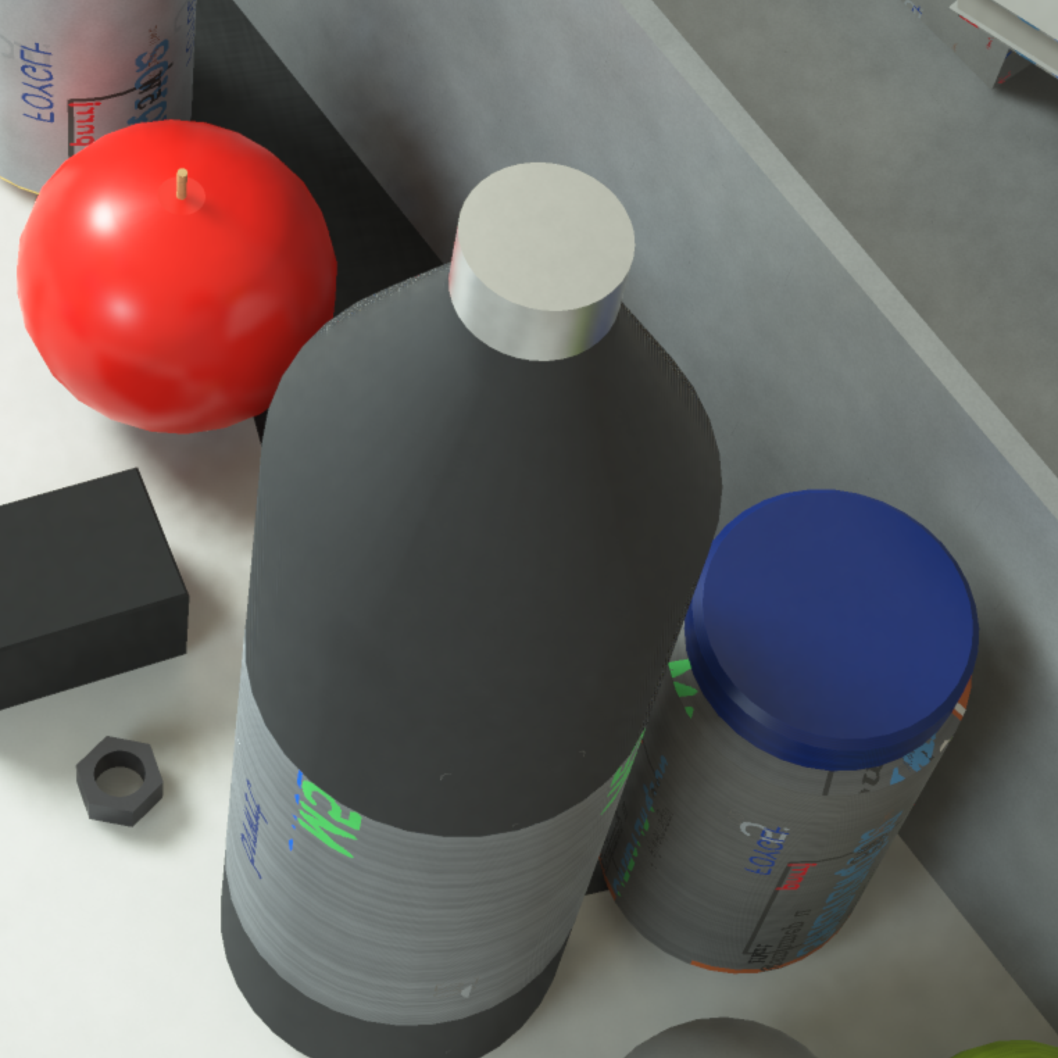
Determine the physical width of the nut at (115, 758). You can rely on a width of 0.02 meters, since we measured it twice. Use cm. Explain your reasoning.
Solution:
Physical span ≈ 2.0 cm, as given
Answer: 2.0 cm
